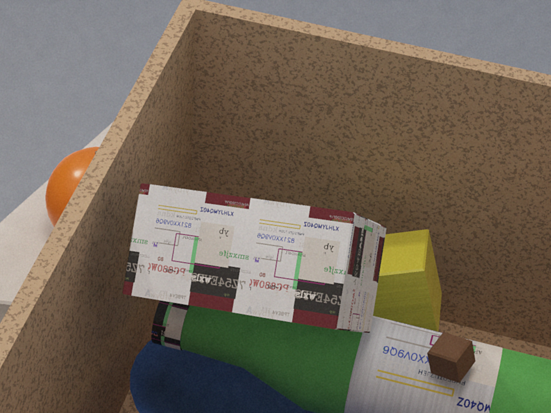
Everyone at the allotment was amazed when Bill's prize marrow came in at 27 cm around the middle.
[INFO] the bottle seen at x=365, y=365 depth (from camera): 72.5 cm
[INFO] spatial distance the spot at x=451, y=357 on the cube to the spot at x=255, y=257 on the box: 11.7 cm
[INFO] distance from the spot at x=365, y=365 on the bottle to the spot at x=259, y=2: 168.2 cm
